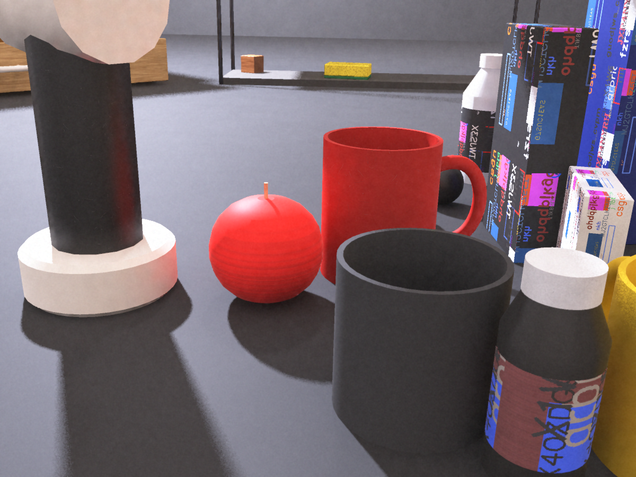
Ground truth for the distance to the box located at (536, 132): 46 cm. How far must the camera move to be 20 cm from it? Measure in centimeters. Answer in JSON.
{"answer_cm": 26}
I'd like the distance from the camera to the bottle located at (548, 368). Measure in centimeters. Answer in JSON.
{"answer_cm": 23.8}
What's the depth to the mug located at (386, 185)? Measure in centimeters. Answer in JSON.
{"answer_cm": 41.3}
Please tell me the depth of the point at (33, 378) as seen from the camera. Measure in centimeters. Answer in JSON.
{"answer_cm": 33.4}
